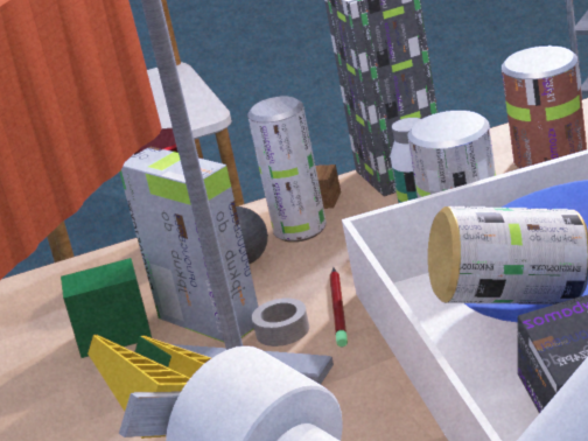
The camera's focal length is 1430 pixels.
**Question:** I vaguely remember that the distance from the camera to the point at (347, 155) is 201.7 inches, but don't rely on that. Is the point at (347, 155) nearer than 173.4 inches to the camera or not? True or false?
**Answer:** true

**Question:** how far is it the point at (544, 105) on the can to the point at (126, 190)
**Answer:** approx. 16.4 inches

